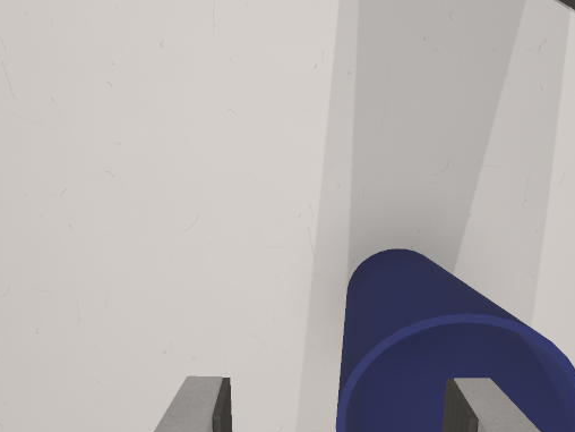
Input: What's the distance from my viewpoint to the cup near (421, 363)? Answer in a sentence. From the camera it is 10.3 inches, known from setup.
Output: It's 10.3 inches.
